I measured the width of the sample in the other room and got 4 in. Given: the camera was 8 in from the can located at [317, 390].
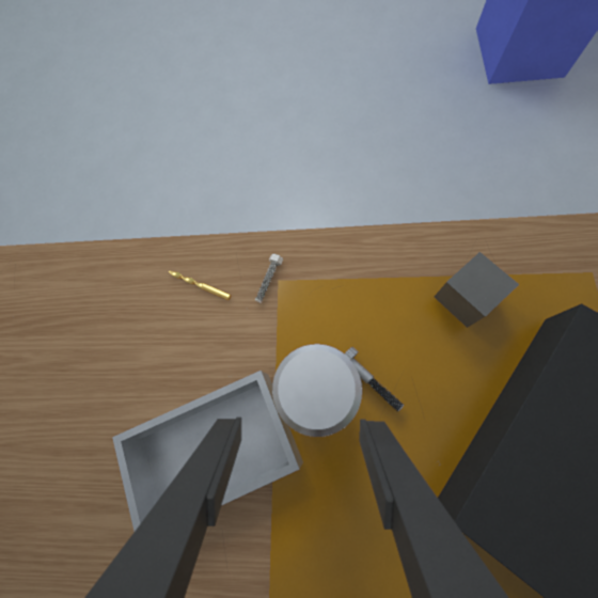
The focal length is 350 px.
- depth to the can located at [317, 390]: 8 in
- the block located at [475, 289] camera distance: 12 in
